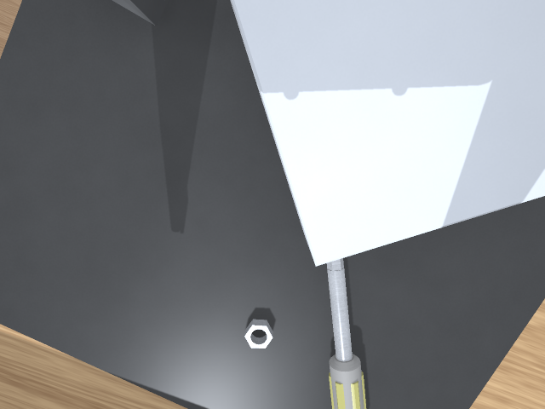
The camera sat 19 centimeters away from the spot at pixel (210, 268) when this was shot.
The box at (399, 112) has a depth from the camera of 13 centimeters.
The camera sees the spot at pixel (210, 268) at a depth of 19 centimeters.
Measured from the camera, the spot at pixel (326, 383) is 20 centimeters away.
